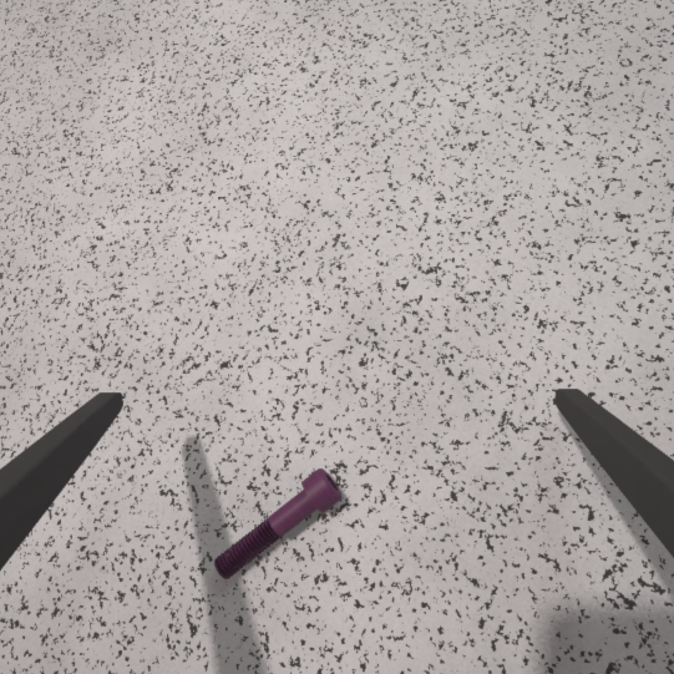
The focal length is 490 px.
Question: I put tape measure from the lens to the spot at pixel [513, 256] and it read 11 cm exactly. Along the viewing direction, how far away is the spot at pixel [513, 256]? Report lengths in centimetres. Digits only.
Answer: 11

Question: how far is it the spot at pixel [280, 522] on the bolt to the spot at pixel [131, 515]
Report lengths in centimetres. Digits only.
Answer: 3.7

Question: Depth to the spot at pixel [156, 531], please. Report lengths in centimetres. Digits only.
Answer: 10.8

